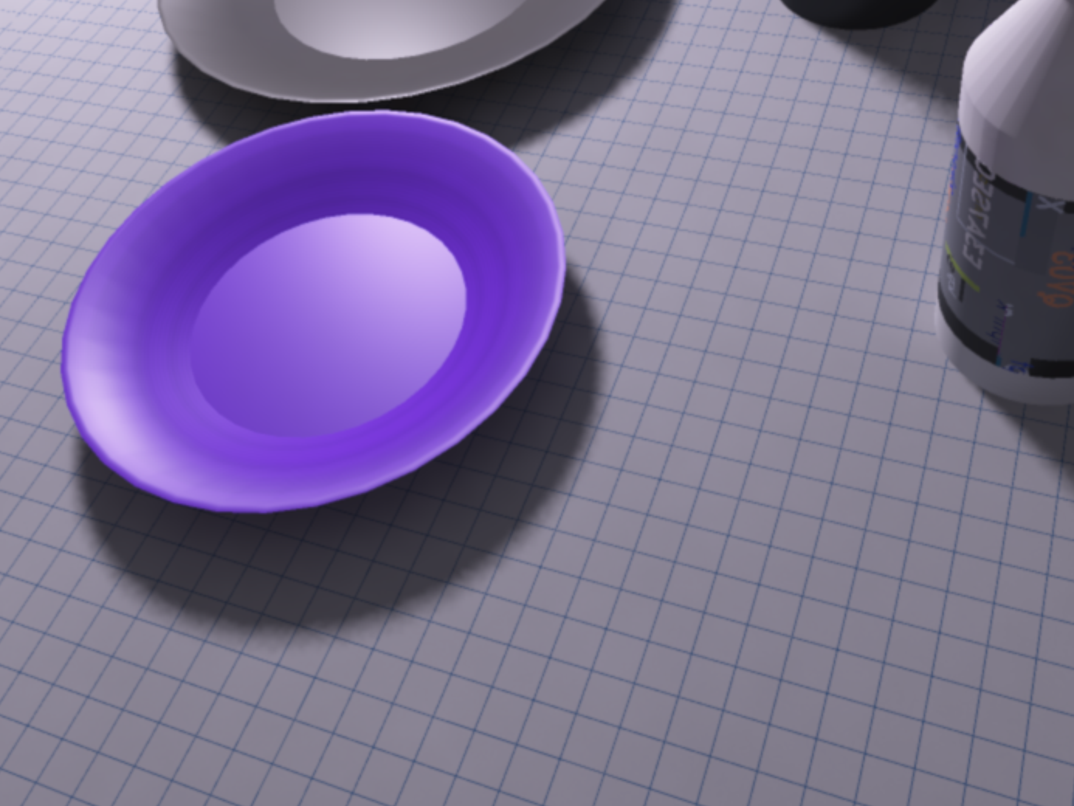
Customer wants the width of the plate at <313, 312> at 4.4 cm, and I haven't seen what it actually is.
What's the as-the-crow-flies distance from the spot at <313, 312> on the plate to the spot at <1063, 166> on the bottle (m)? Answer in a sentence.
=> I get 0.269 m.
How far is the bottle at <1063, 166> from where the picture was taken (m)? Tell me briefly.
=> Around 0.328 m.
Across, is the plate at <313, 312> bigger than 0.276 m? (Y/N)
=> N.
